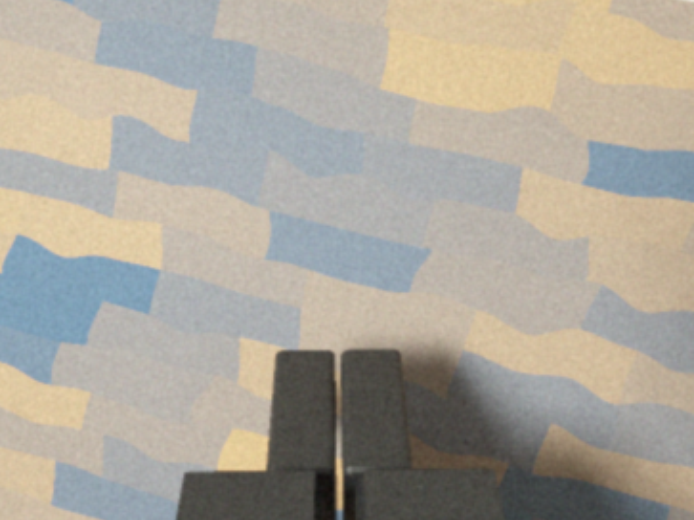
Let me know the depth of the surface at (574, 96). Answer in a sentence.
In camera coordinates, the surface at (574, 96) has a depth of 12 cm.
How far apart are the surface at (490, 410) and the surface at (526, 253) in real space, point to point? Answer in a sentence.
The straight-line distance between the surface at (490, 410) and the surface at (526, 253) is 2.7 cm.
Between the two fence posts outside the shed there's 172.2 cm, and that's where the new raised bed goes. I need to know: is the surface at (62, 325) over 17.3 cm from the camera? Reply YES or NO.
NO
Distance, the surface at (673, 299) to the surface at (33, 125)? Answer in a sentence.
The Euclidean distance from the surface at (673, 299) to the surface at (33, 125) measures 11 cm.
